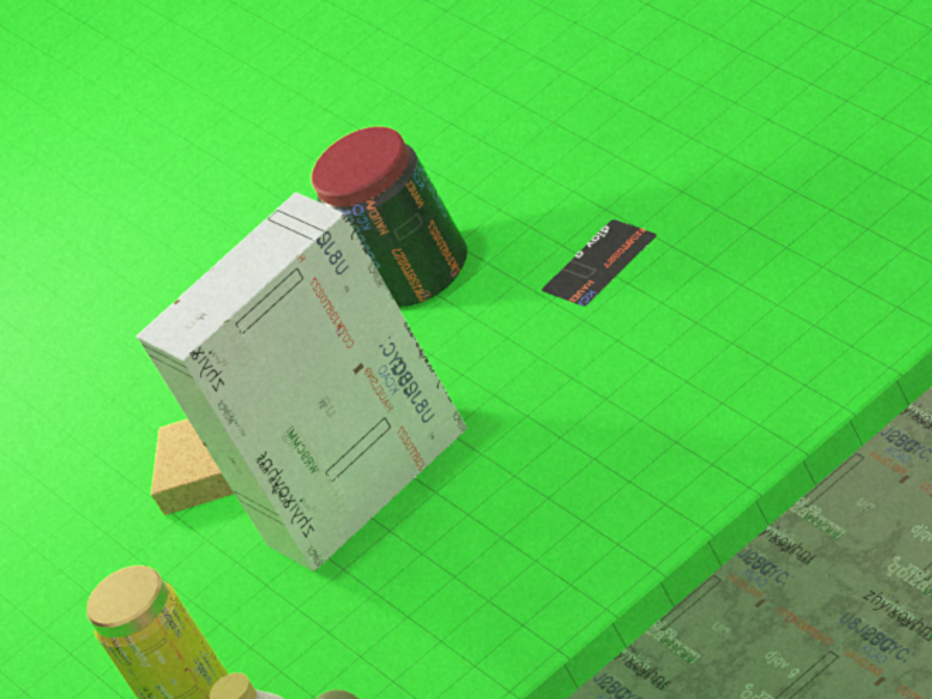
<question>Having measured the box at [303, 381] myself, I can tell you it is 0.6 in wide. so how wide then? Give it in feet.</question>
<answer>It looks closer to 0.6 ft, so I'd double-check that 0.6 in.</answer>
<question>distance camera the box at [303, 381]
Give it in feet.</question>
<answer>~10.5 ft</answer>
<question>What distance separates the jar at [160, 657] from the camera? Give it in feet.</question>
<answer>~10.1 ft</answer>
